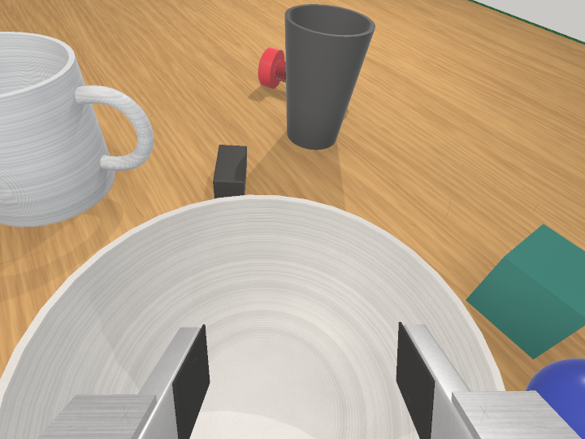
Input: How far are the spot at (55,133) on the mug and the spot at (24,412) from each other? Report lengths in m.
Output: 0.144 m
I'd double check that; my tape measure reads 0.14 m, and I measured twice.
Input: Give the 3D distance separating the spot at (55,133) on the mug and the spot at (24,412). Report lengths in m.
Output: 0.14 m
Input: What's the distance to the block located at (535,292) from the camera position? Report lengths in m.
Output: 0.171 m
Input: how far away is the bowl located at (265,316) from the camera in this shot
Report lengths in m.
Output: 0.182 m
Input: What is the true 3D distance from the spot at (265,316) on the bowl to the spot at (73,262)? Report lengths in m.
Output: 0.115 m
